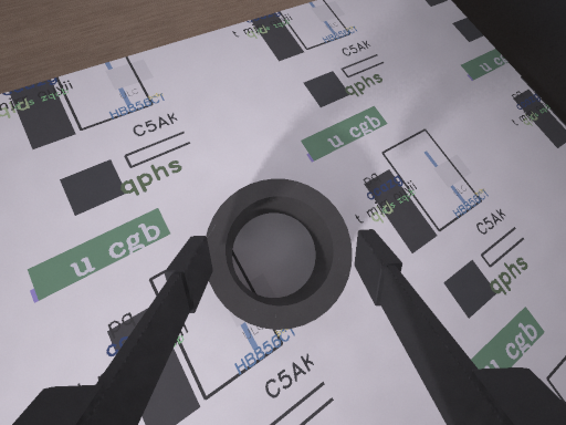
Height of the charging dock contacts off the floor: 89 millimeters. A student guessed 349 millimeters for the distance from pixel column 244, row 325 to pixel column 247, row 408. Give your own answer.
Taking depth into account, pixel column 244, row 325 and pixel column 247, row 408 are 58 millimeters apart.
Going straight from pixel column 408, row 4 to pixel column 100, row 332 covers 523 millimeters.
